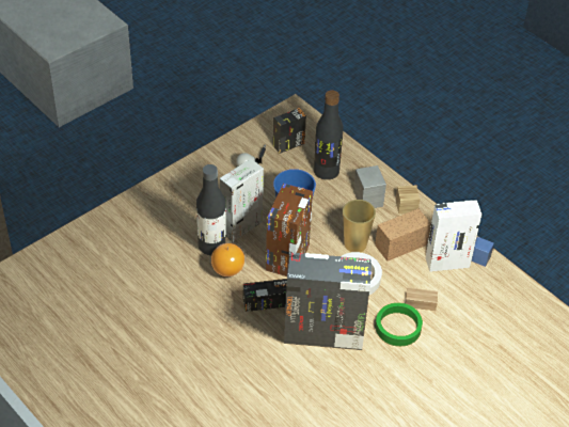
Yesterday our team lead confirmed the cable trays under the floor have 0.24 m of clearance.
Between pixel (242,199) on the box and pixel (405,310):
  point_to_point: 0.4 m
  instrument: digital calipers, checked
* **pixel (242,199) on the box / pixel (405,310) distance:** 0.4 m
